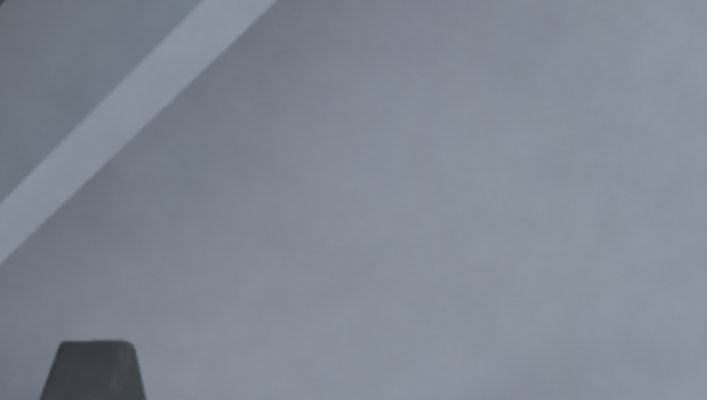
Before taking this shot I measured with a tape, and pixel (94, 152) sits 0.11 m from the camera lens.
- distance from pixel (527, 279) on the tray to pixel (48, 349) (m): 0.07
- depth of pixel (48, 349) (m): 0.19
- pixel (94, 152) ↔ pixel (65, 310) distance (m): 0.08
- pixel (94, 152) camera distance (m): 0.11
